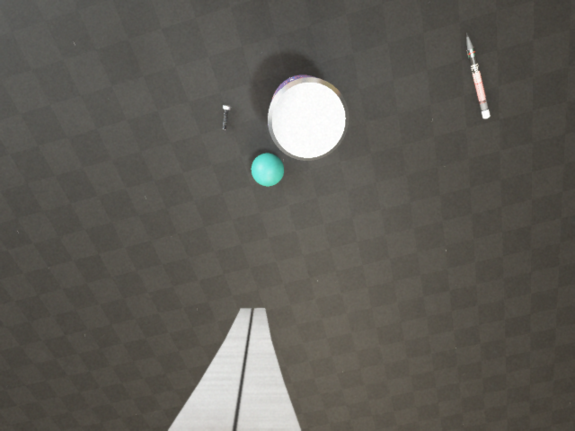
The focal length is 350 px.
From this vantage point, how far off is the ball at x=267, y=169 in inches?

16in.

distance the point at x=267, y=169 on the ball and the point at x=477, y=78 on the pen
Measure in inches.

10in.

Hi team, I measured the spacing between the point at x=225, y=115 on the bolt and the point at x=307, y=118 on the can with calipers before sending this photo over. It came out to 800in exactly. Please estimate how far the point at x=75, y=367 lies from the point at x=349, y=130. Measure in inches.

23in.

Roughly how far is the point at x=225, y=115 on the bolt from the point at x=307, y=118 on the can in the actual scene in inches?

It looks closer to 5in, so I'd double-check that 800in.

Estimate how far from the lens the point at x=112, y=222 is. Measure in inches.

18in.

